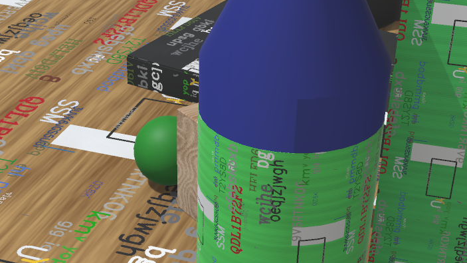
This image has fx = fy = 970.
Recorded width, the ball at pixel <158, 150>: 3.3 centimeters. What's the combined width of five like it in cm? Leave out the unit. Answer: 16.5
